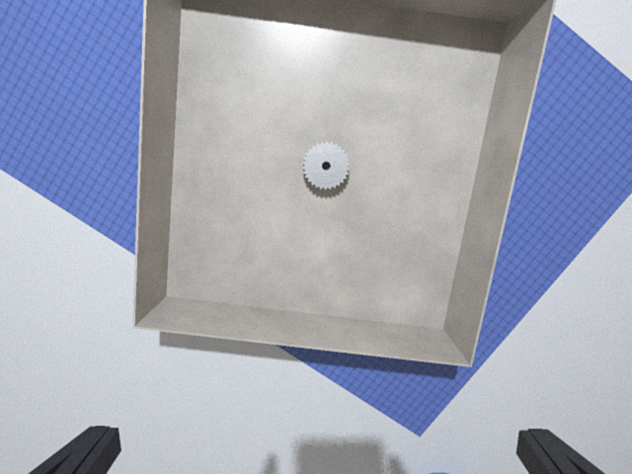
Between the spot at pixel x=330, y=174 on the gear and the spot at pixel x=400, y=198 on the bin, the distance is 0.08 meters.
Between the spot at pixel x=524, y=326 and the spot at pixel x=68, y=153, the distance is 0.516 meters.
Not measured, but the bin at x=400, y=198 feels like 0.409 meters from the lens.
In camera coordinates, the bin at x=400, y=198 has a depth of 0.399 meters.
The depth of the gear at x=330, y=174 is 0.373 meters.
